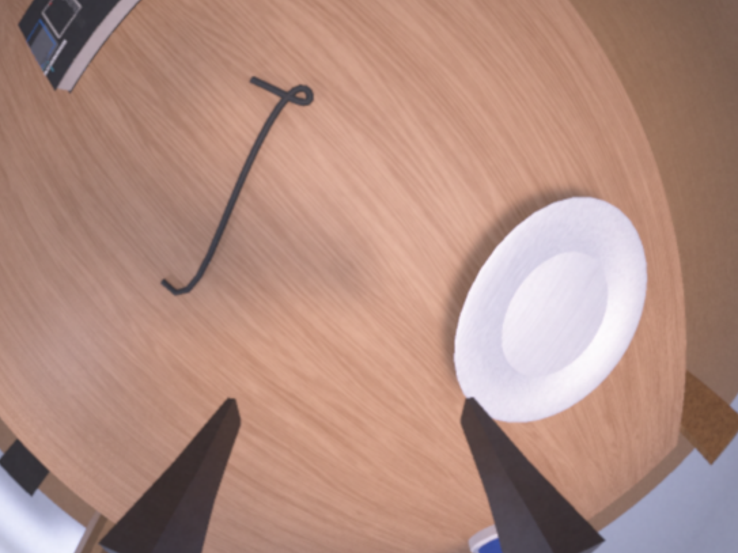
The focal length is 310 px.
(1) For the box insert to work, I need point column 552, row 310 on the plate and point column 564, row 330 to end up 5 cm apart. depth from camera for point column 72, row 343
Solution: 20 cm
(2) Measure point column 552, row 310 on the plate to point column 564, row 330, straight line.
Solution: 3 cm
